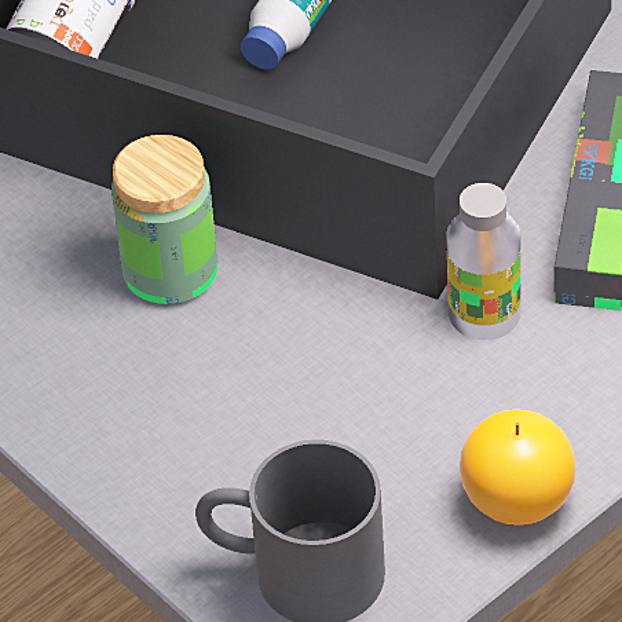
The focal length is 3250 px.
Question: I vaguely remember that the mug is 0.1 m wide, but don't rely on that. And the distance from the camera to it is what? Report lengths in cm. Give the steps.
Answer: Actual size ≈ 8.9 cm
Opposite edges: (258, 569), (380, 494)
Size in pixels = sqrt((380 - 258)^2 + (569 - 494)^2) = 143 px
Depth = focal length * actual size / size in pixels = 3250 * 8.9 / 143 = 202.3 cm
